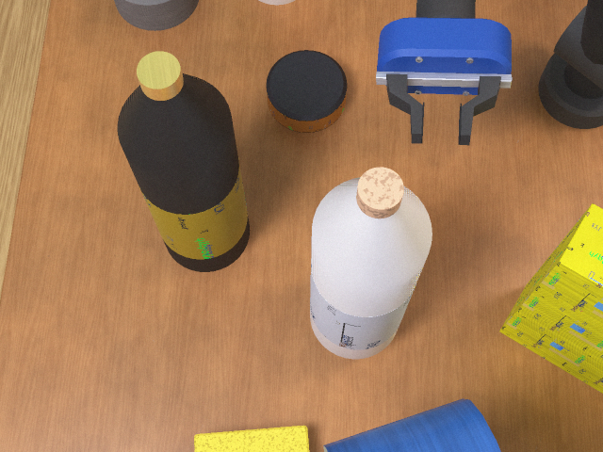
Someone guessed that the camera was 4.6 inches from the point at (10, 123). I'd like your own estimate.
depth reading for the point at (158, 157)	25 inches
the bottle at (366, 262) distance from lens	23.5 inches
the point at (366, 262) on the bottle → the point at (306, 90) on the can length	13.6 inches
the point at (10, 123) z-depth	63.5 inches
